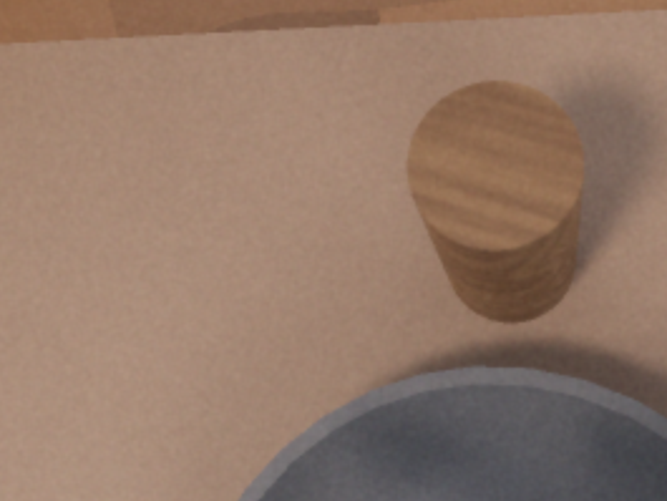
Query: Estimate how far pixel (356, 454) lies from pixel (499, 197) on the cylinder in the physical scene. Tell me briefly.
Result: I get 2.6in.
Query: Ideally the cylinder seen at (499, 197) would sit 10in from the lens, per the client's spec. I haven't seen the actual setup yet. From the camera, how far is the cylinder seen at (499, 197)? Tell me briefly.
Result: Around 6.7in.
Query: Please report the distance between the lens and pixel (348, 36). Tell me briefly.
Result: That's 10in.
